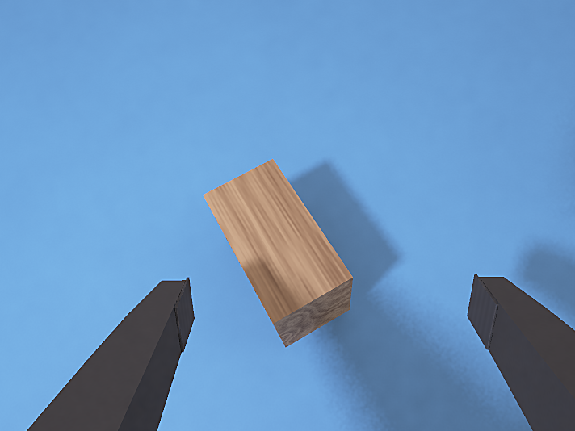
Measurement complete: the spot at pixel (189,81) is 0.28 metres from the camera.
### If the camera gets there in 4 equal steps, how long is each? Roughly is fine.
0.07 metres

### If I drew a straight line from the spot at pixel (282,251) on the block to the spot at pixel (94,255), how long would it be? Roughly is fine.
0.11 metres

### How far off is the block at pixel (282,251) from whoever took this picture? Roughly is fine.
0.17 metres

